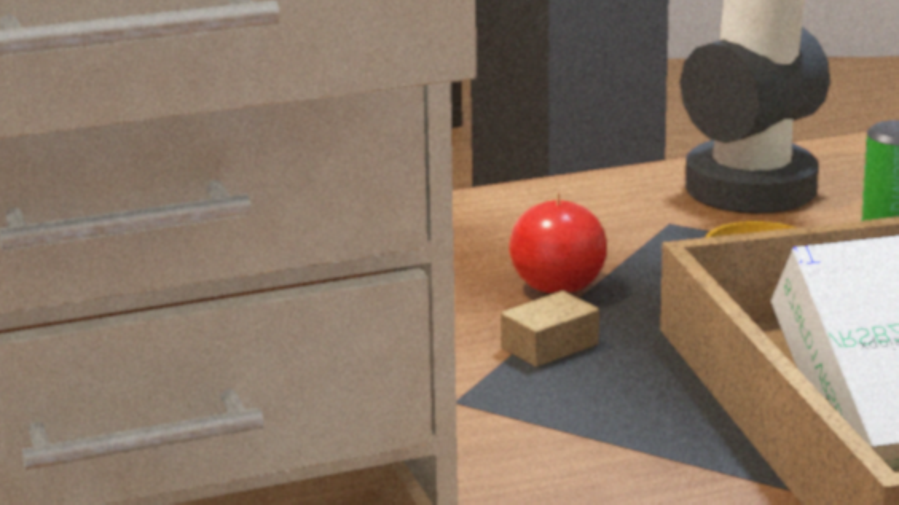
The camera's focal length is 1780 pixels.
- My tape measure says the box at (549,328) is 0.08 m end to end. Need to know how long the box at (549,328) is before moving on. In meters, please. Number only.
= 0.08
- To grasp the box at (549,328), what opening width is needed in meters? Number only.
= 0.05
